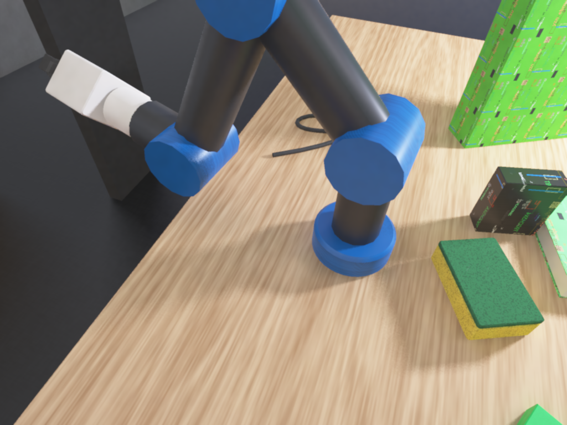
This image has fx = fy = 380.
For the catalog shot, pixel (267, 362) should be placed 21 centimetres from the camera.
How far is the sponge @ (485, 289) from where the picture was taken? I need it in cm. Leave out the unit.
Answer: 37.3
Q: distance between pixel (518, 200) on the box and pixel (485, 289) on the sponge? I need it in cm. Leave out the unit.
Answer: 12.1
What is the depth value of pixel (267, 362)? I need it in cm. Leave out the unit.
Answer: 35
